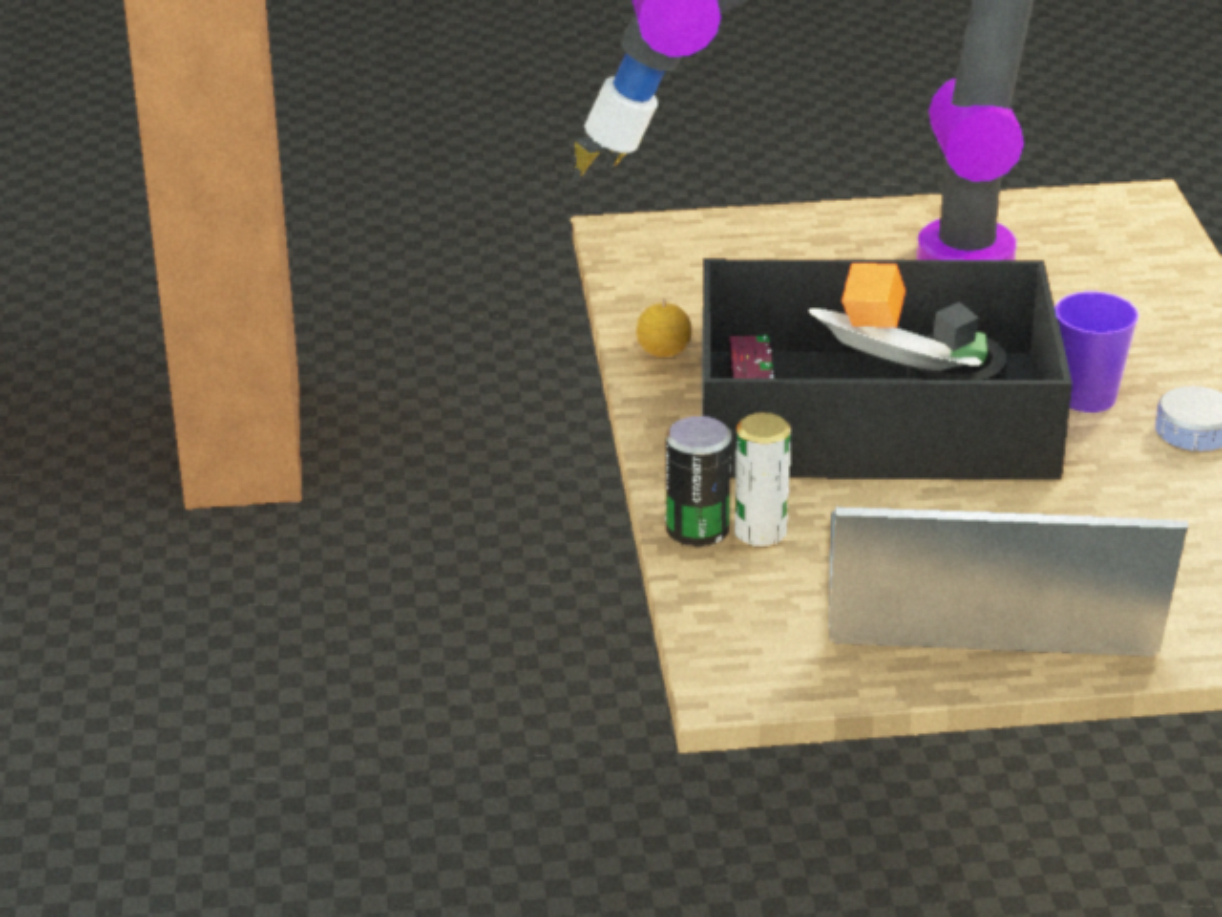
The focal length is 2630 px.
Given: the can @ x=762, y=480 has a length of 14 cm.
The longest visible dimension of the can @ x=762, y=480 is 14 cm.
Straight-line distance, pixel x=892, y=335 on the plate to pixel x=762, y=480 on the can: 36 cm.
